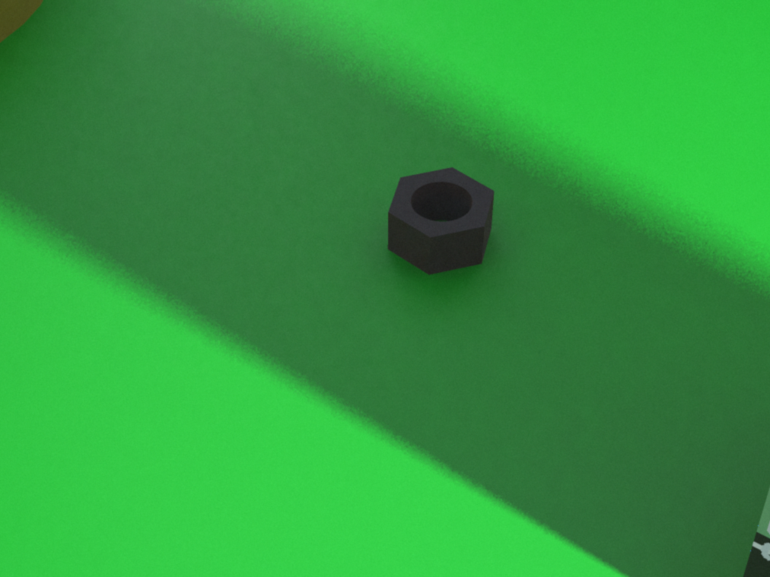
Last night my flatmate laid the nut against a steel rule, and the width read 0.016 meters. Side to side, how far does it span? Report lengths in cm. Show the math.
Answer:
Real size ≈ 1.6 cm, as given
So the width is 1.6 cm.
